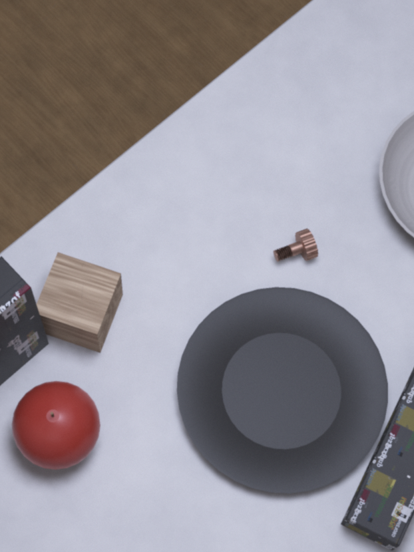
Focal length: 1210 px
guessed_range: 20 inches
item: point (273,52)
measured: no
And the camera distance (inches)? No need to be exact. roughly 48 inches
